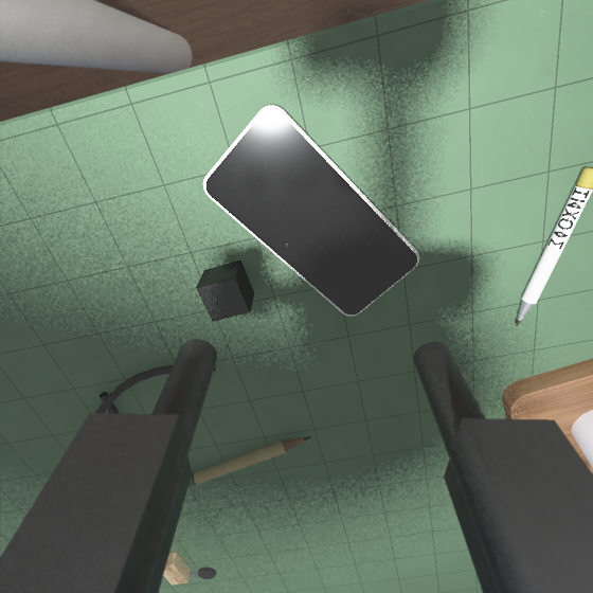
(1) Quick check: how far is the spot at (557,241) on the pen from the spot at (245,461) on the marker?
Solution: Close to 314 mm.
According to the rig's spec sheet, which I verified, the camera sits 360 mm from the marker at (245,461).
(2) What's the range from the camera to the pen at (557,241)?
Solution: That's 254 mm.
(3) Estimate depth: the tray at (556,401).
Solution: That's 332 mm.
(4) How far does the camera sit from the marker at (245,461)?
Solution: Using the given value, 360 mm.
